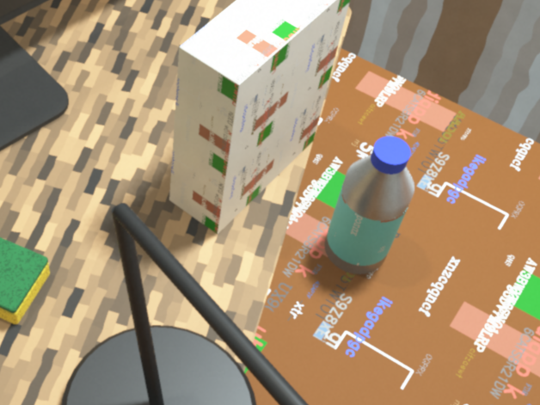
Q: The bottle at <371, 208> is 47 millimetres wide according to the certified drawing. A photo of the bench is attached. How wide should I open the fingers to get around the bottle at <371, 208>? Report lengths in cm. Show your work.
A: True size = 4.7 cm (as stated)
So the width is 4.7 cm.
